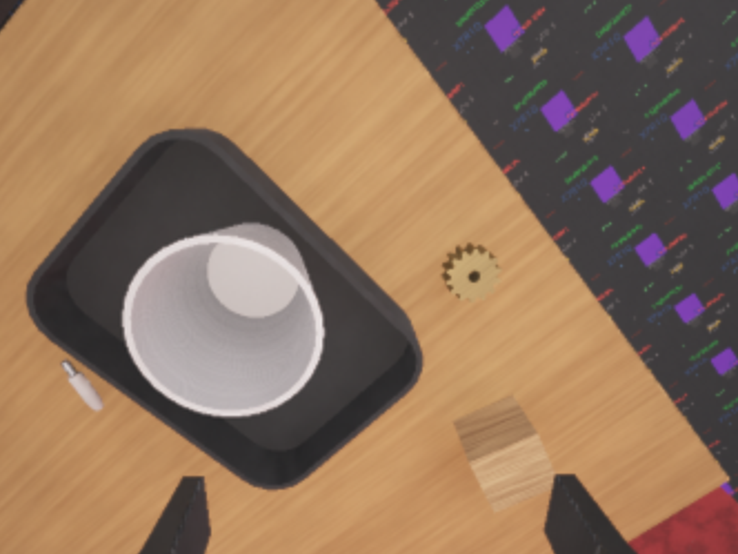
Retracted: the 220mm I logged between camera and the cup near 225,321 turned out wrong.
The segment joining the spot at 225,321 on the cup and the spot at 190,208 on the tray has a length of 67mm.
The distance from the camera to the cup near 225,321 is 284mm.
